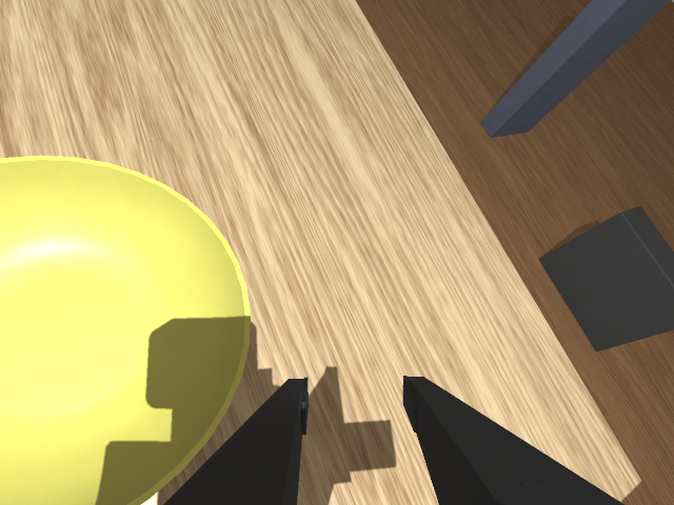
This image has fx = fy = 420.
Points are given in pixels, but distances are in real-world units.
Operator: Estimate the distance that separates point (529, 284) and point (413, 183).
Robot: About 45.5 inches, straight-line.
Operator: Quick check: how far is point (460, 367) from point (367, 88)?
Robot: About 11 inches.
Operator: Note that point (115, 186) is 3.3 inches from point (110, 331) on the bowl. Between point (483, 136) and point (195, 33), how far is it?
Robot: Straight line: 59.1 inches.
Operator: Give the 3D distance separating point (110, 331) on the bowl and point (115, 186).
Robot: 3.3 inches
